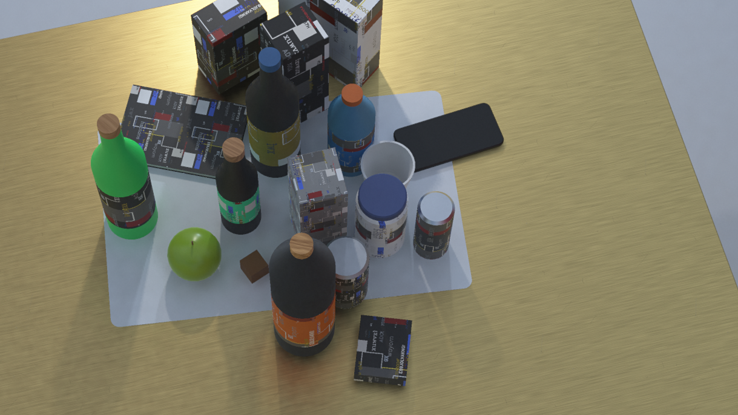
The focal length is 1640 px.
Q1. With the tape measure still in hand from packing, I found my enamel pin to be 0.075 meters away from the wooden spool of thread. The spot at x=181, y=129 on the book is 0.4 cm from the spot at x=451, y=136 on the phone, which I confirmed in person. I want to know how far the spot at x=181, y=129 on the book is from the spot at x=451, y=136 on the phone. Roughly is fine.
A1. That 0.4 cm doesn't fit this picture. I'd estimate 0.4 meters.

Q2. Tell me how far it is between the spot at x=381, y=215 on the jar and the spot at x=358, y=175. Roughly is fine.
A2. 0.2 meters.

